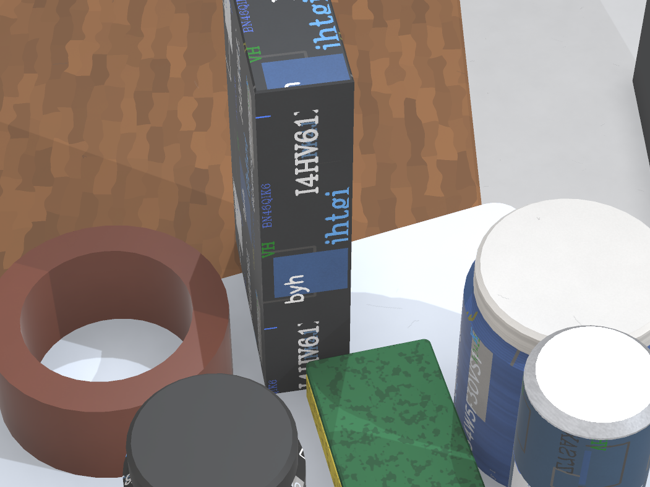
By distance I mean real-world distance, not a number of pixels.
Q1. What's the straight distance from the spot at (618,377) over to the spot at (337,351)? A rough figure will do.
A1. Looks like 0.18 metres.

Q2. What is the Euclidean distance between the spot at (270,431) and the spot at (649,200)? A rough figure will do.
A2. Around 1.55 metres, point to point.

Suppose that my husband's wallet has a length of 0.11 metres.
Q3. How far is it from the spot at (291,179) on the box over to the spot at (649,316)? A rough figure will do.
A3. About 0.15 metres.

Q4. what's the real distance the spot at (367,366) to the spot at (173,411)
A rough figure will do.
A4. Roughly 0.15 metres in a straight line.

